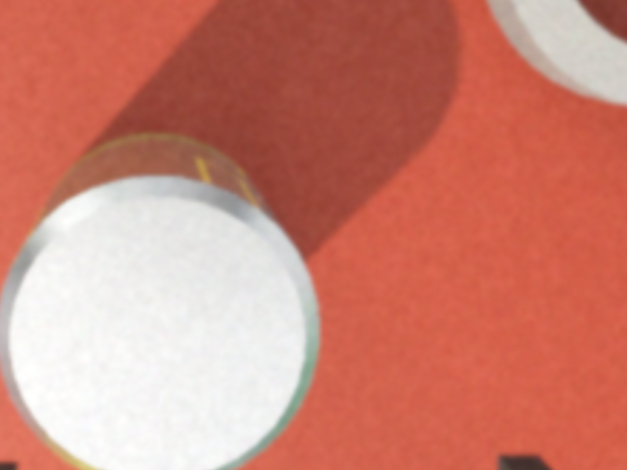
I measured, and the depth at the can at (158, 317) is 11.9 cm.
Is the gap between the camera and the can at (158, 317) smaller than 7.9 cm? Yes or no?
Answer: No
